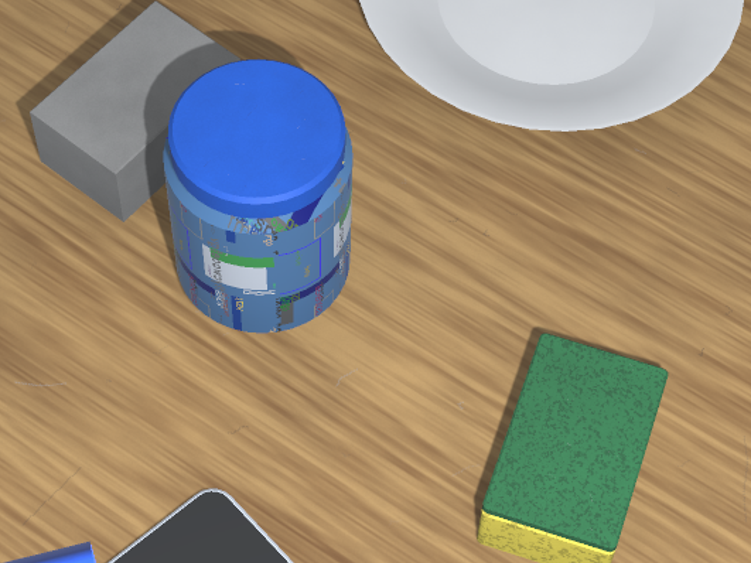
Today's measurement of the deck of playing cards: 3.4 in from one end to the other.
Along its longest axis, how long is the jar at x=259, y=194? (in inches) 5 in
